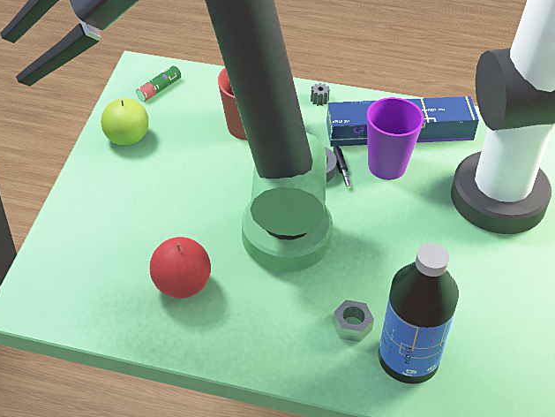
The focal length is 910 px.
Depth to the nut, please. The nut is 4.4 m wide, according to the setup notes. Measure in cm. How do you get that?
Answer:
4.4 m can't be right, so I'll go by the picture.
Real size ≈ 4.4 cm
Opposite edges: (333, 317), (373, 324)
Apparent size = √((373 - 333)² + (324 - 317)²) = 41 px
Distance = focal length × real size / apparent size = 910 × 4.4 / 41 = 97.7 cm
